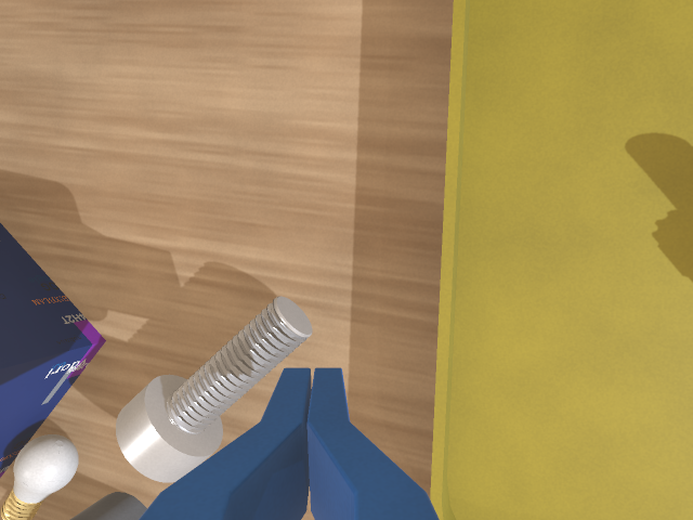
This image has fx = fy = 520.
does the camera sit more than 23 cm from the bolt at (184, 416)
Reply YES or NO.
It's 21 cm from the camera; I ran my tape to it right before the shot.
NO
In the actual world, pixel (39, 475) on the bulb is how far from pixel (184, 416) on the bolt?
8.7 cm
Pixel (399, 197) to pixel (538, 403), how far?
9.5 cm
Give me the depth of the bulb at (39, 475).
23.7 cm
